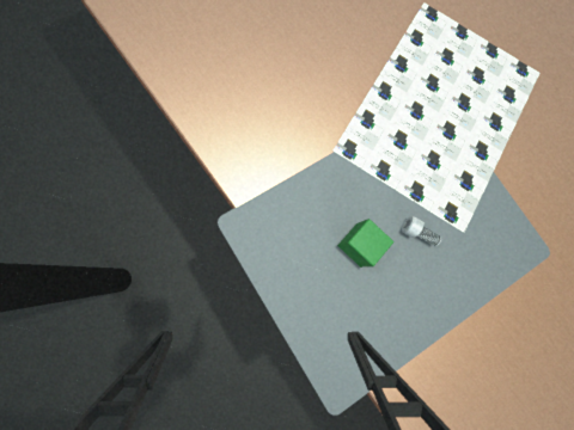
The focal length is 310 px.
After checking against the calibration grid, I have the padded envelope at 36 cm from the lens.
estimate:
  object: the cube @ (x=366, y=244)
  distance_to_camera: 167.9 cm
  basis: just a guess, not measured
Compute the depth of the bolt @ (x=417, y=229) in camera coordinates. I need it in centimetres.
Approximately 40.9 cm.
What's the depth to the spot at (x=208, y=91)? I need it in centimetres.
Approximately 42.1 cm.
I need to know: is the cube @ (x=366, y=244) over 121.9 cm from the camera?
Nope.
